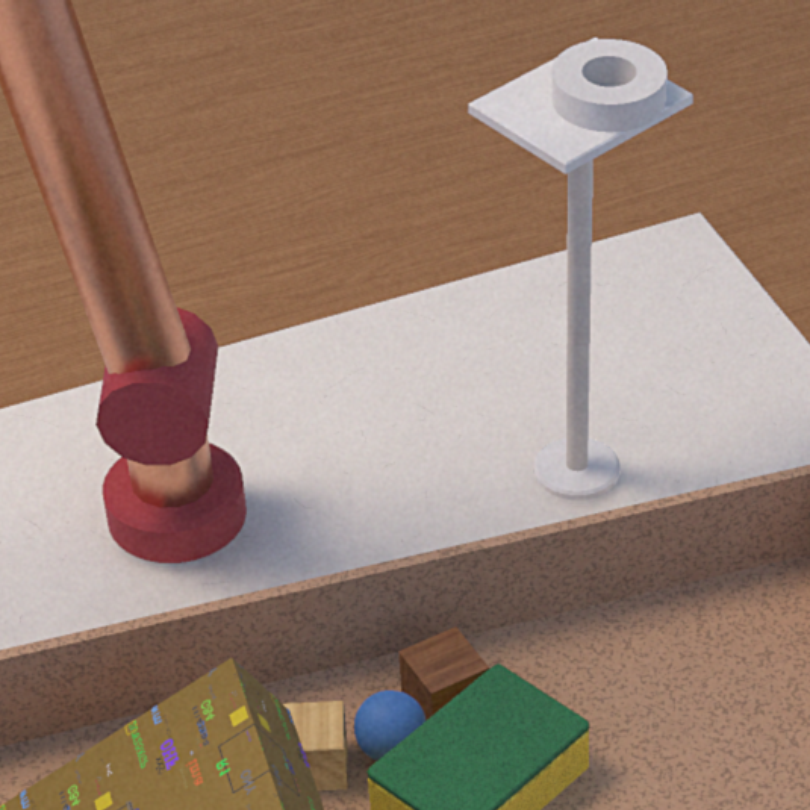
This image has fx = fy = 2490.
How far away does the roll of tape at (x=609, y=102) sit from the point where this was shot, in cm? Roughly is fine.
141 centimeters
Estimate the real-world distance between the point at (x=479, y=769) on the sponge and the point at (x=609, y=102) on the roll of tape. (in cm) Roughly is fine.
39 centimeters
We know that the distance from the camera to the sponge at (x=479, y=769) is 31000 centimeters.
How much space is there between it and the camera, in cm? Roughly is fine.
It looks closer to 142 centimeters, so I'd double-check that 31000 centimeters.
